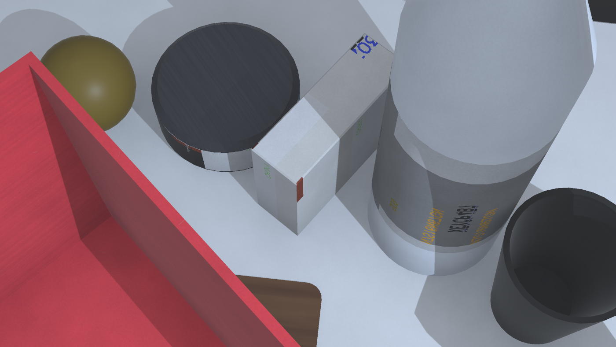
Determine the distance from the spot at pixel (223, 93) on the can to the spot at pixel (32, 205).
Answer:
My estimate is 12.6 cm.
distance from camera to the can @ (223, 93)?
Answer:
I'd say 50.5 cm.
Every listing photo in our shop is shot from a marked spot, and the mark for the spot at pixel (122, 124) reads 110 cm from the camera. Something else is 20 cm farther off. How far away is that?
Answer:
That would be 130 cm.
